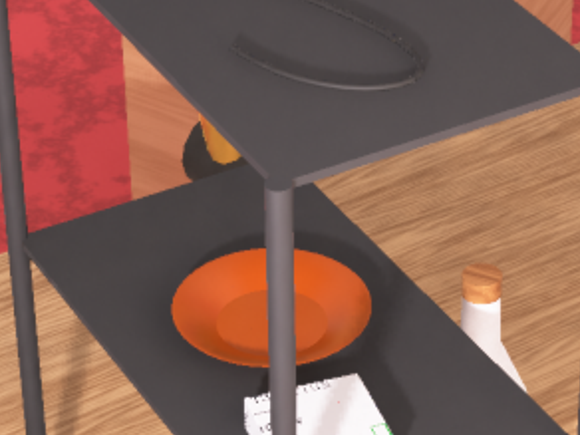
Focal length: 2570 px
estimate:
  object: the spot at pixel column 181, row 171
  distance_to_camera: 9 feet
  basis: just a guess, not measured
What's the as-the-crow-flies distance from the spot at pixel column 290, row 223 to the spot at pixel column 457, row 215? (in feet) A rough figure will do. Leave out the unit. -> 3
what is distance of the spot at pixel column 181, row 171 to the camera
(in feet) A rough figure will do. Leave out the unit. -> 12
